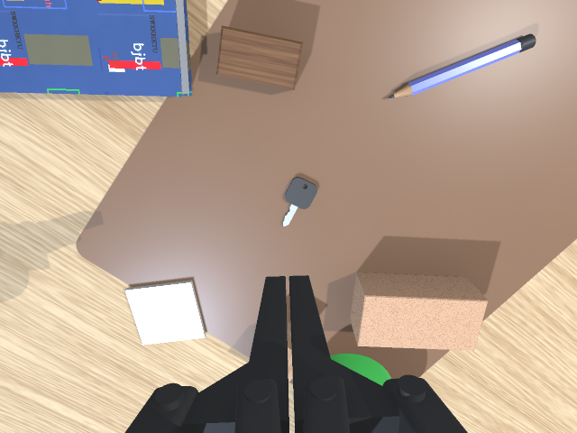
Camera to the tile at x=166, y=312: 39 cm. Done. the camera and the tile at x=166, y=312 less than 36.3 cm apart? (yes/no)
no
